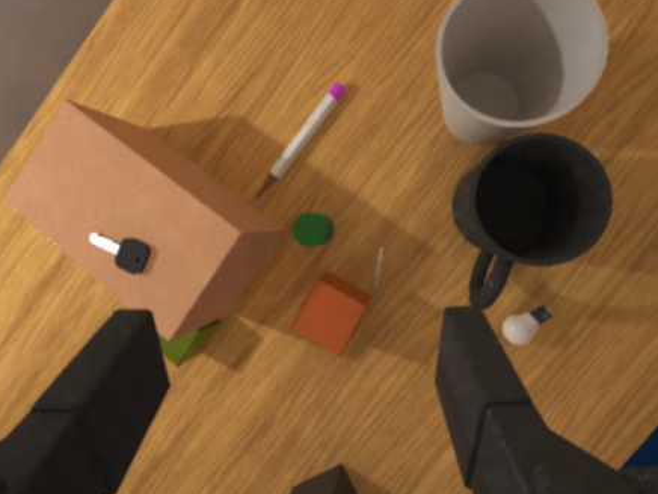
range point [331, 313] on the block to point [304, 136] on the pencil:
14.2 cm
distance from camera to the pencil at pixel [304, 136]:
29.7 cm
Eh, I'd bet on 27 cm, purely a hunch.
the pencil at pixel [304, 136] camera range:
29.7 cm
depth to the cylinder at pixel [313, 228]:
27.9 cm
